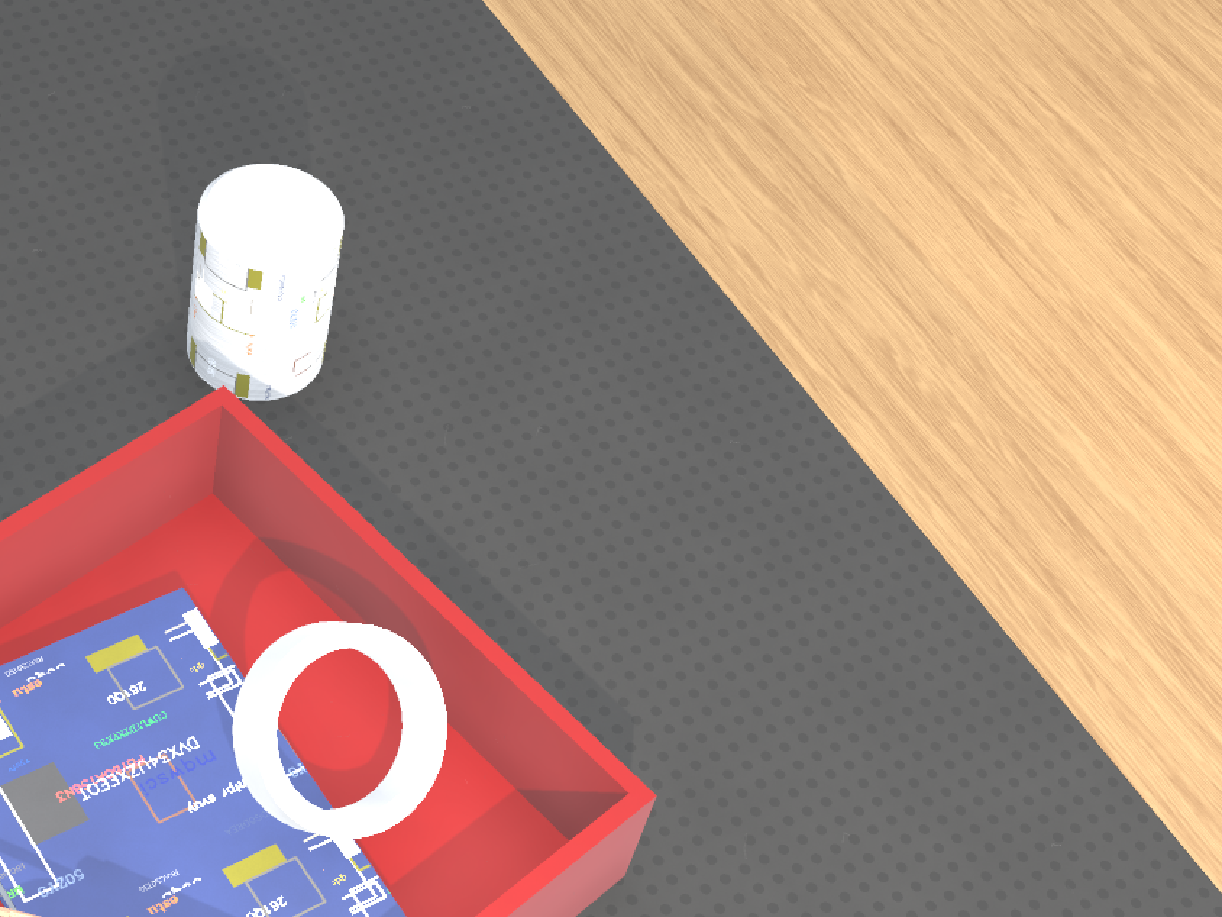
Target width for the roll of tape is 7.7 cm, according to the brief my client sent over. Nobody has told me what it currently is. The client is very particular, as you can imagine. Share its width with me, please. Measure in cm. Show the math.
Depth ≈ 115.0 cm
Opposite edges: (233, 730), (446, 730)
Size in the image = 446 − 233 = 213 px
Focal length ≈ 2530 px
Real size = depth × size in the image / focal length = 115.0 × 213 / 2530 = 9.7 cm
